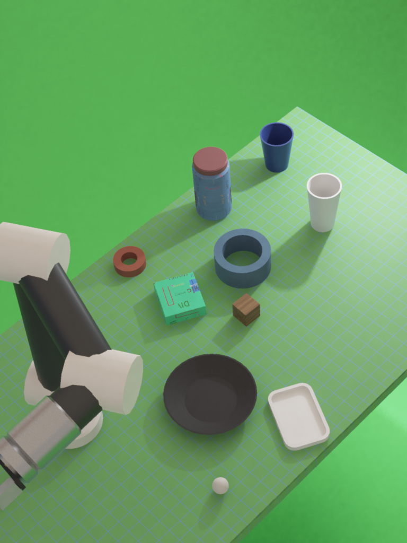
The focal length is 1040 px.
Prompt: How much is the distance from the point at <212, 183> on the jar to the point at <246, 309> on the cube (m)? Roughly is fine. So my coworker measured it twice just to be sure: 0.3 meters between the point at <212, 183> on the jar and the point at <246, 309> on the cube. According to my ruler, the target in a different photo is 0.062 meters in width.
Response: I'll go with the given 0.3 meters.

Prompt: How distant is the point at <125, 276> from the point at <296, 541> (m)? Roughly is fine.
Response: Straight line: 0.9 meters.

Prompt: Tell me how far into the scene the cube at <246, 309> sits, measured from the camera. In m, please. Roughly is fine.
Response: Depth: 2.2 meters.

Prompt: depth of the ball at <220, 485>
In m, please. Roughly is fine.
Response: Depth: 1.9 meters.

